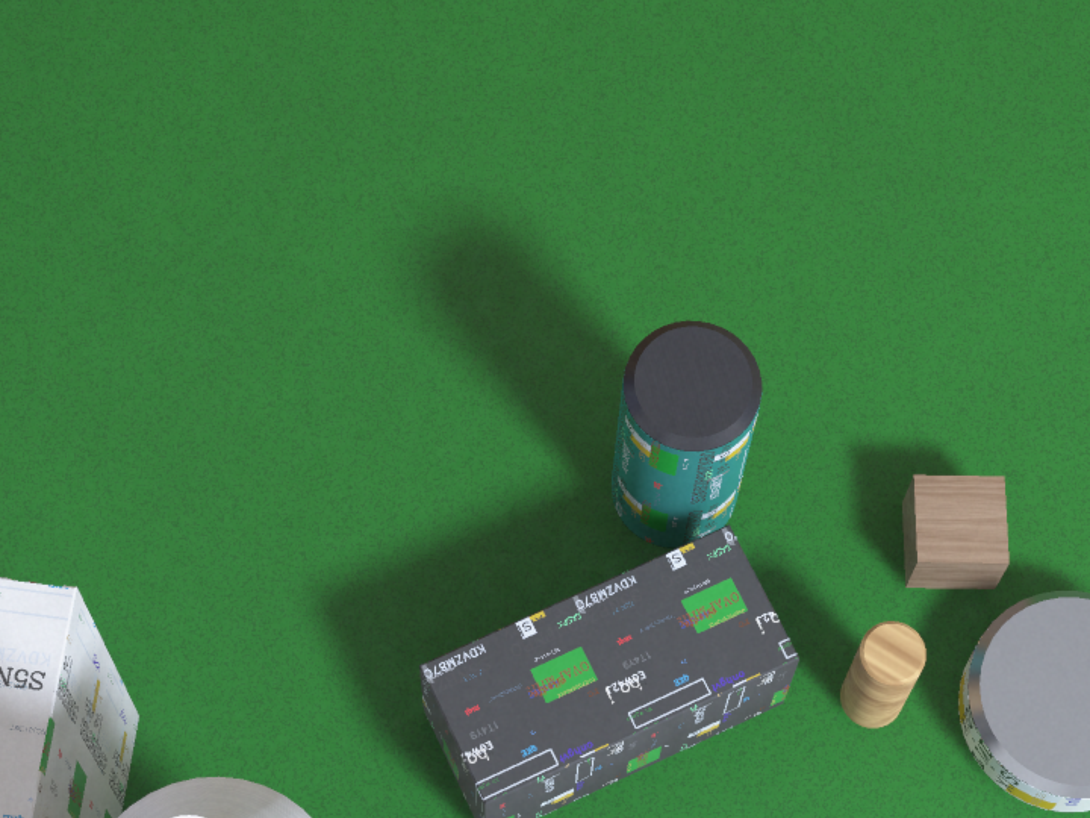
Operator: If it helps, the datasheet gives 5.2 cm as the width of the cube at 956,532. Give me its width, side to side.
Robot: 5.2 cm
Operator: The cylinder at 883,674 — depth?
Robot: 139 cm
